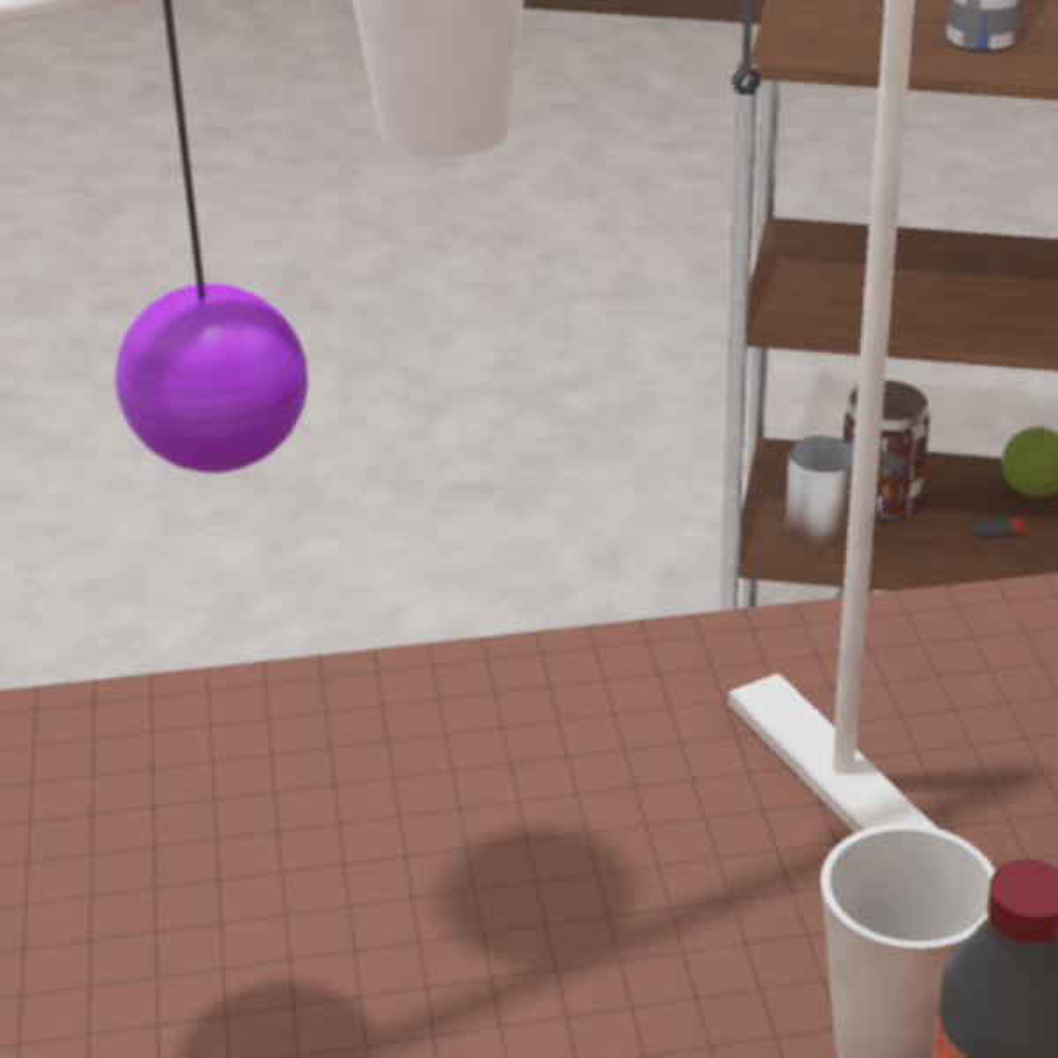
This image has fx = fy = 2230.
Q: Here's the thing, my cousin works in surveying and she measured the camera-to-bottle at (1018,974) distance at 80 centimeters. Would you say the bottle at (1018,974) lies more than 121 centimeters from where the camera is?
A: no
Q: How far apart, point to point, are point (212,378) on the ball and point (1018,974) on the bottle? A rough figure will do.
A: 35 centimeters
